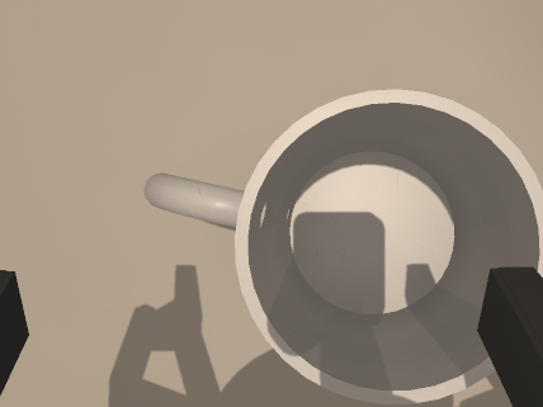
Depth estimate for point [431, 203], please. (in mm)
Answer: 244
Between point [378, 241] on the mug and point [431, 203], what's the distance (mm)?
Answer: 25
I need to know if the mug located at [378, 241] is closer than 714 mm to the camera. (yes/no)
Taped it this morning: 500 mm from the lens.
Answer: yes
